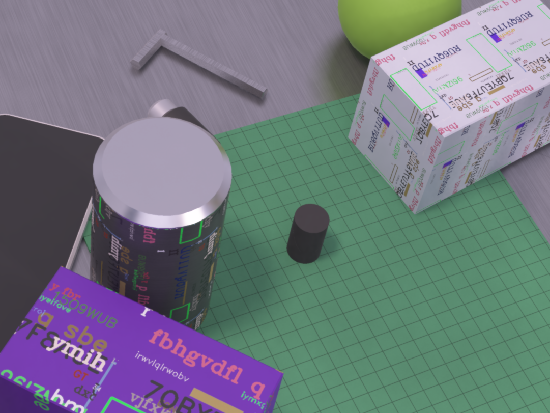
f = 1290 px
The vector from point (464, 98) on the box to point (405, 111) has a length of 3 cm.
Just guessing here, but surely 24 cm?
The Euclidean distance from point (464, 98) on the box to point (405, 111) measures 3 cm.
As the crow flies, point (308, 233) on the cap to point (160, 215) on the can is 14 cm.
